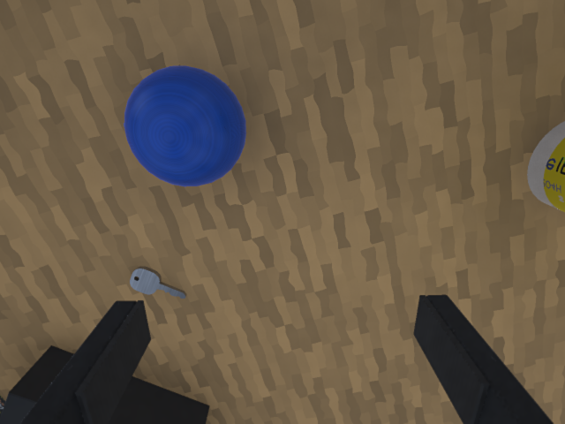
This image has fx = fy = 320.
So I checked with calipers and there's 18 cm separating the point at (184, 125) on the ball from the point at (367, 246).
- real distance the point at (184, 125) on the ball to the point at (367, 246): 18 cm.
